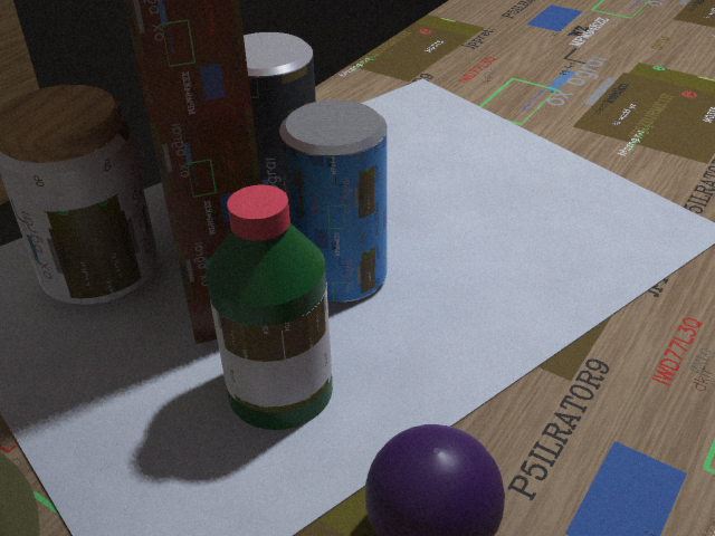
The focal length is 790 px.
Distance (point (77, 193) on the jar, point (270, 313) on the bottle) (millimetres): 166
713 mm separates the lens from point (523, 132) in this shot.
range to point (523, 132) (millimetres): 713
